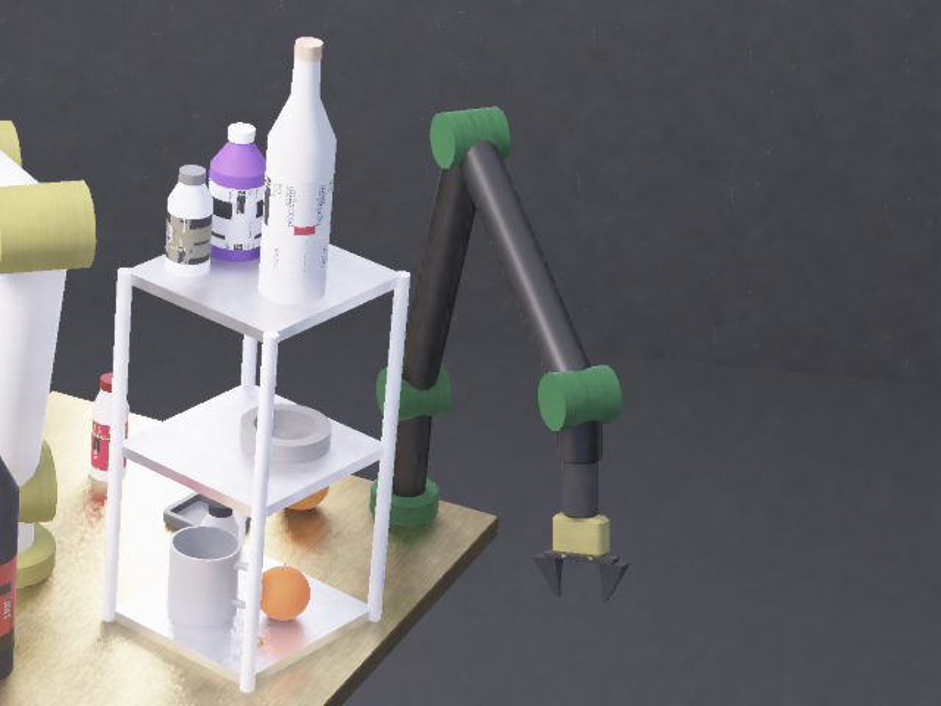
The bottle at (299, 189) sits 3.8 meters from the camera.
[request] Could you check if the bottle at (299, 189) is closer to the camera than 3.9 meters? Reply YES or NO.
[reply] YES
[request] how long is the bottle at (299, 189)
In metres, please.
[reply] around 0.3 meters
